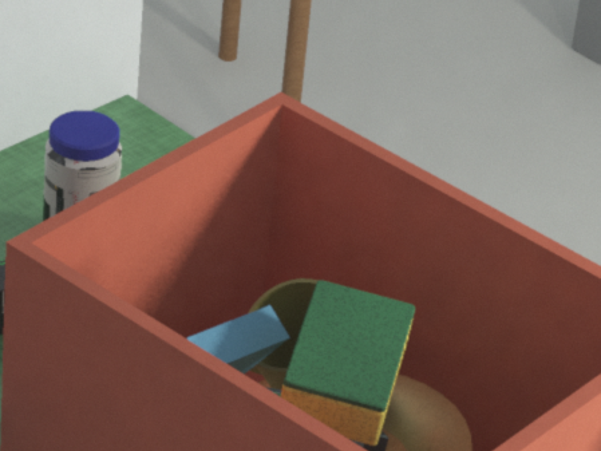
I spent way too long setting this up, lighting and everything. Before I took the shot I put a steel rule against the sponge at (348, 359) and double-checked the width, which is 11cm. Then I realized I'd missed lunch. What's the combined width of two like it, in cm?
22cm
